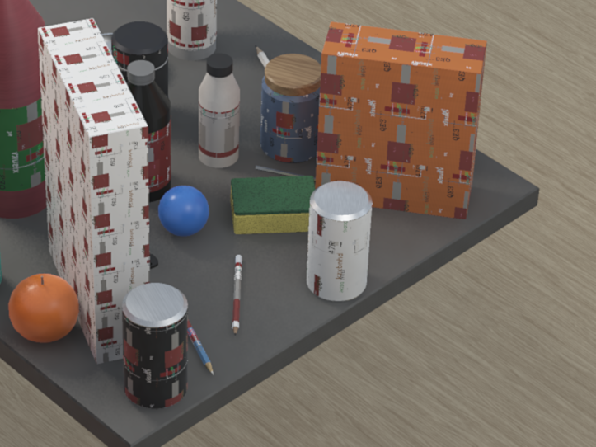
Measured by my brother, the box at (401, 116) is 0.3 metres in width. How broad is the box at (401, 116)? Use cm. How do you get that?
Actual span: about 30.0 cm, as given
There's nothing to calculate: the width is 30.0 cm.
